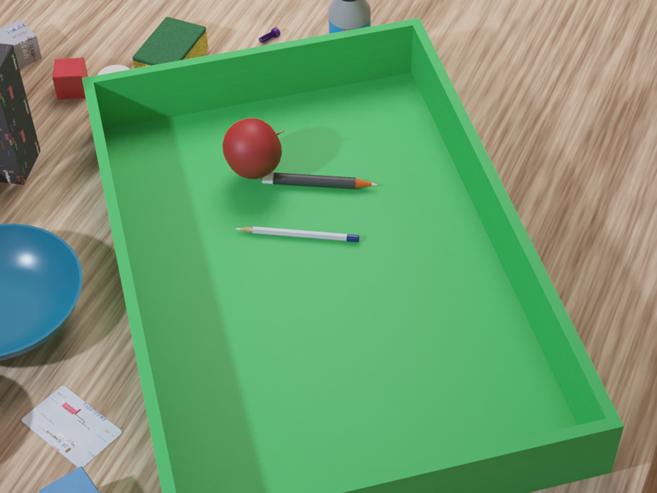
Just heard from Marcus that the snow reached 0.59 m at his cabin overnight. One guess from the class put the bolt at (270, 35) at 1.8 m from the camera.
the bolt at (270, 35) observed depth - 1.578 m.
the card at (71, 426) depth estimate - 1.195 m.
